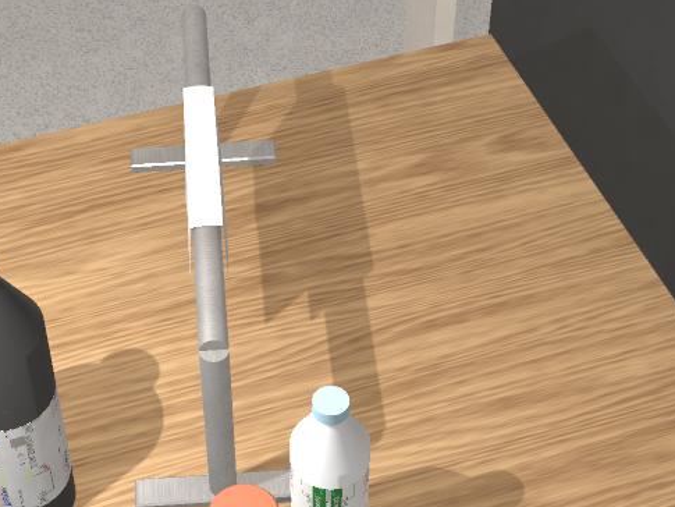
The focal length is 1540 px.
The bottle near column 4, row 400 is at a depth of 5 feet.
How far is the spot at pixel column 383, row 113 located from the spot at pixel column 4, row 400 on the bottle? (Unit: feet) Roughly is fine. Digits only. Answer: 3
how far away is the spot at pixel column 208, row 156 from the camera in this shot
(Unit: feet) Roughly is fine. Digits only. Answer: 6
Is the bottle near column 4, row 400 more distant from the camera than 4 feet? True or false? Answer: True.
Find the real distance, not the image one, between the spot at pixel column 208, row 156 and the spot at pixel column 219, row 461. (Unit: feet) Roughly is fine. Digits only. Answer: 1
